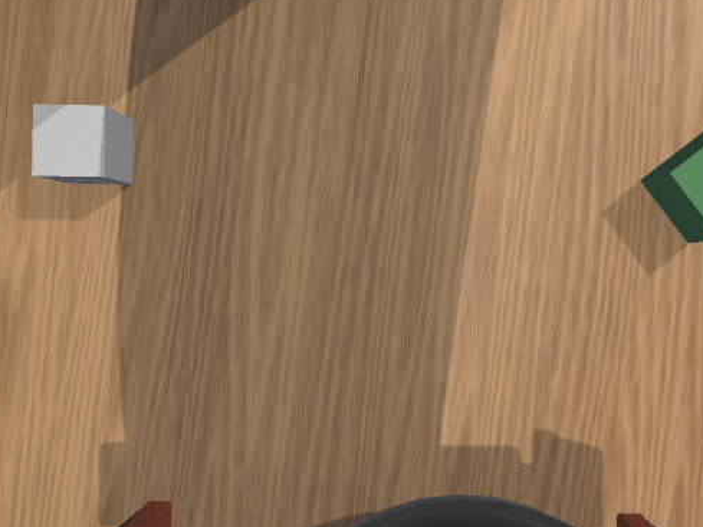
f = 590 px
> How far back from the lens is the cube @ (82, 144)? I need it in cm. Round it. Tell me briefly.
It's roughly 19 cm from the lens.
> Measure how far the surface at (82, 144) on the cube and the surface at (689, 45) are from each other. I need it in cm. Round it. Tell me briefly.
About 22 cm apart.
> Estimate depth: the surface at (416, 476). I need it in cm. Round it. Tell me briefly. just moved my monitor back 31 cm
I'd say 22 cm.
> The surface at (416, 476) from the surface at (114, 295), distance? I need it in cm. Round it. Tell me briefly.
Straight line: 13 cm.
